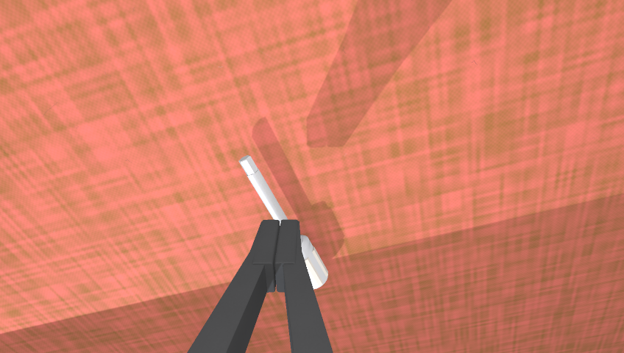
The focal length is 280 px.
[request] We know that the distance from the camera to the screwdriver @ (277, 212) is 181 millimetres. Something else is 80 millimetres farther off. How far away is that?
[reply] 261 millimetres.
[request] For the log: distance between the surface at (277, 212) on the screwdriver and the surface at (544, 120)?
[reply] Approx. 172 millimetres.
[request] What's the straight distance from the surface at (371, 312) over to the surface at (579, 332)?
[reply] Approx. 206 millimetres.
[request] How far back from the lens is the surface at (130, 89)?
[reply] Approx. 157 millimetres.
